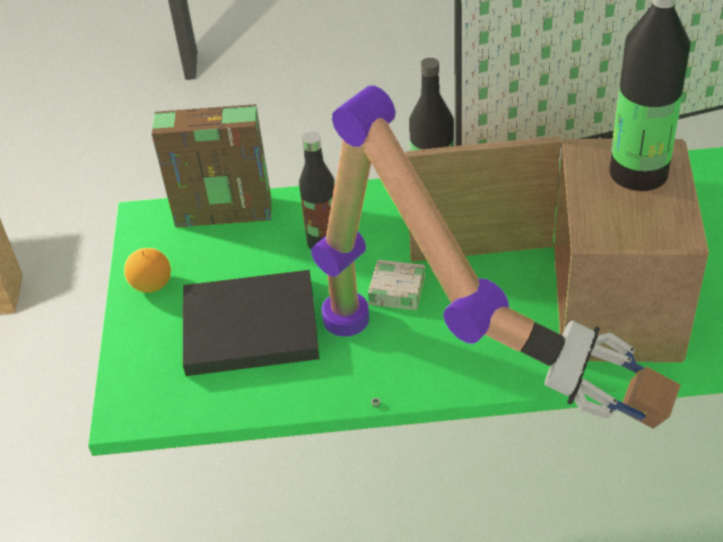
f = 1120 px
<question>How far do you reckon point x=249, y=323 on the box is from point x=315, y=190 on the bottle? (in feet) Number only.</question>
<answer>0.8</answer>
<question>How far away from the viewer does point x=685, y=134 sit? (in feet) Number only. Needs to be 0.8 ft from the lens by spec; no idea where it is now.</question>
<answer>10.6</answer>
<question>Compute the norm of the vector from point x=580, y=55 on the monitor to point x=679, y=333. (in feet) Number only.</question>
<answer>1.5</answer>
